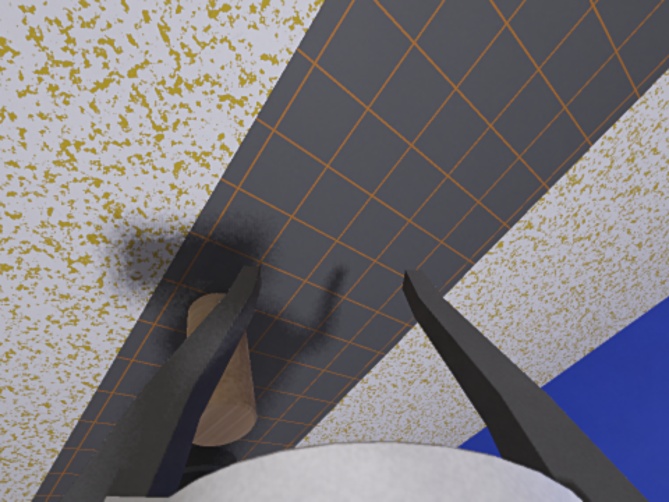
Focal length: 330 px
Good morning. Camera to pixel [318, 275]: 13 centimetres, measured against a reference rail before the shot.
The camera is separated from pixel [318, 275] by 13 centimetres.
